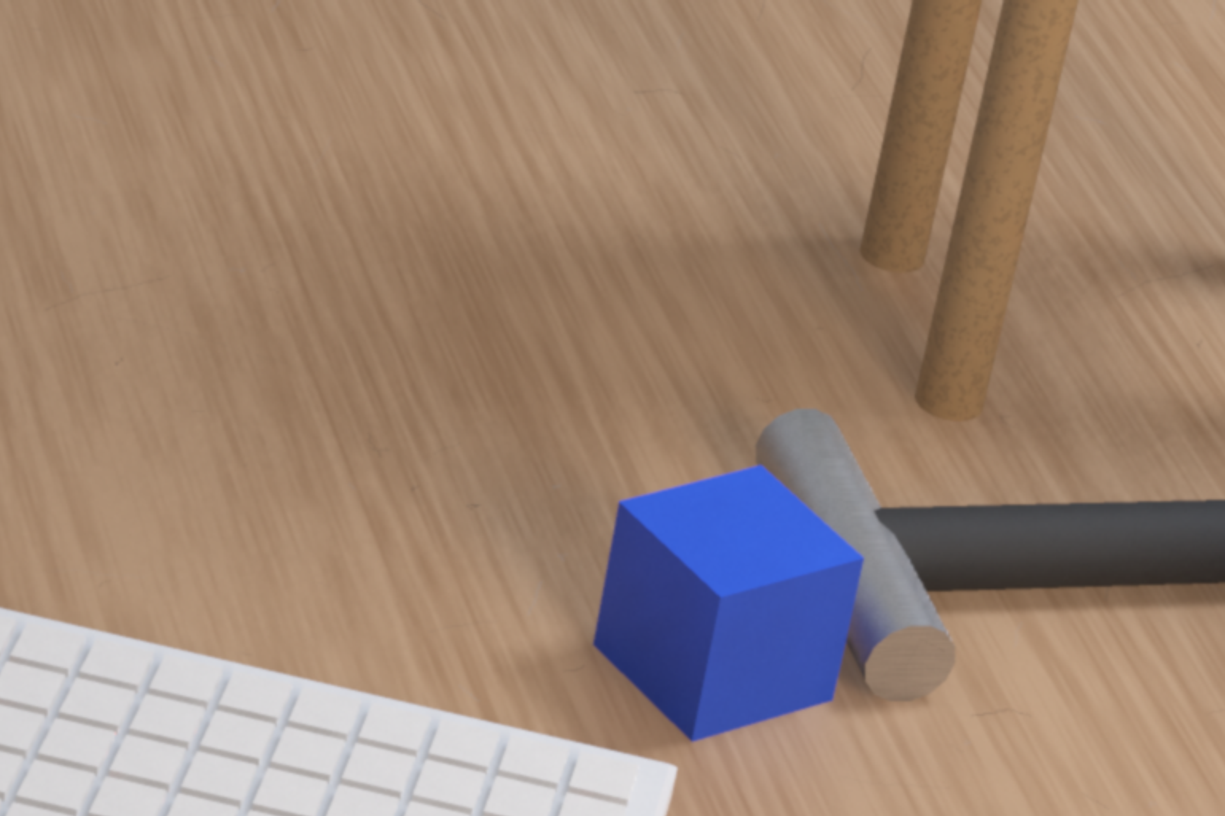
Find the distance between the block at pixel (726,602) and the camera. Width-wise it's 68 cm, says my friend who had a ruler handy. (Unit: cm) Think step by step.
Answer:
68 cm can't be right, so I'll go by the picture.
True span: about 6.8 cm
Edges: (606, 581), (848, 625)
Apparent span = sqrt((848 - 606)^2 + (625 - 581)^2) = 246 px
Focal length: about 4440 px
Distance = focal length * true span / apparent span = 4440 * 6.8 / 246 = 122.7 cm
